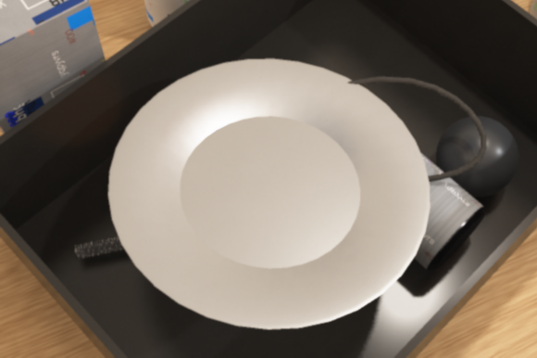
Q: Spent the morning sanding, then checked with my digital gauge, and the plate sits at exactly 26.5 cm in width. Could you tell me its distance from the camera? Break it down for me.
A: True size = 26.5 cm (from the question)
Edge pixels: (108, 194), (429, 194)
Size in pixels = 429 - 108 = 321 px
Focal length ≈ 820 px
Depth = focal length × true size / size in pixels = 820 × 26.5 / 321 = 67.7 cm
